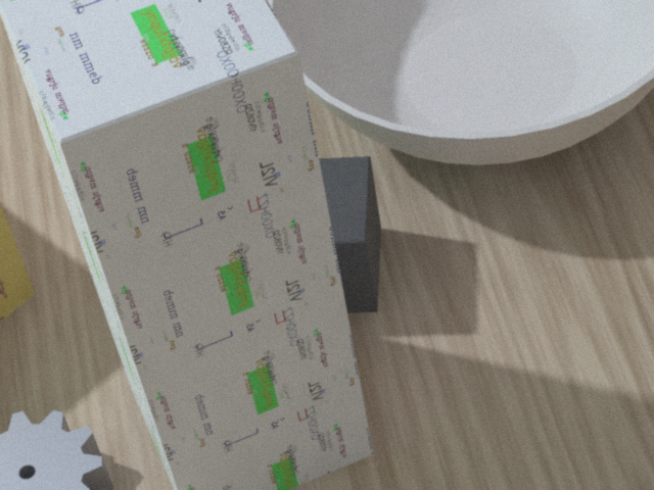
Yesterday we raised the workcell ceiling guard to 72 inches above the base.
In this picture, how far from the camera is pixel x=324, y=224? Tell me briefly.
The camera sees pixel x=324, y=224 at a depth of 21.6 inches.
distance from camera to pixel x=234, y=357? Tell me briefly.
The range from the camera to pixel x=234, y=357 is 22.7 inches.
